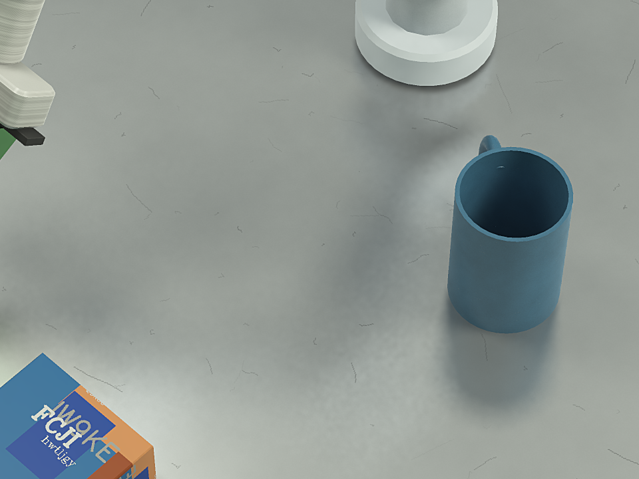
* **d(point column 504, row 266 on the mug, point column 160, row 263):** 25 cm
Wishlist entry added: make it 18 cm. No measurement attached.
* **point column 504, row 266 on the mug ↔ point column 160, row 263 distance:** 25 cm
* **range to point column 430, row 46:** 188 cm
